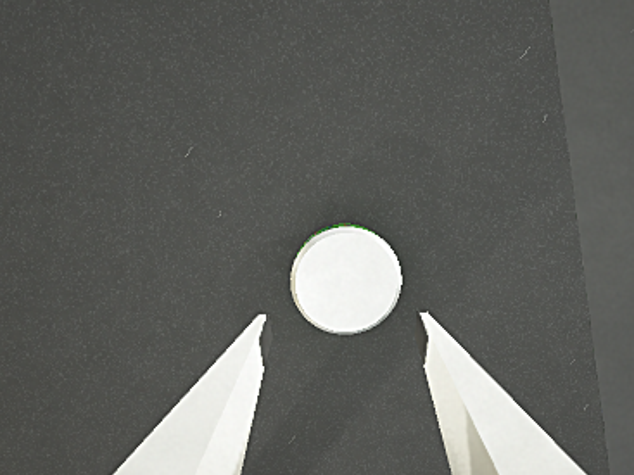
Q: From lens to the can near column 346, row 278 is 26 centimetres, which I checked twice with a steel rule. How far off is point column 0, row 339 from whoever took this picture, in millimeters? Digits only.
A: 313
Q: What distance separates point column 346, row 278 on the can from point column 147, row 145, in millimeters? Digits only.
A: 193
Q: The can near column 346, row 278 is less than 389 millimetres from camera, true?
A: yes
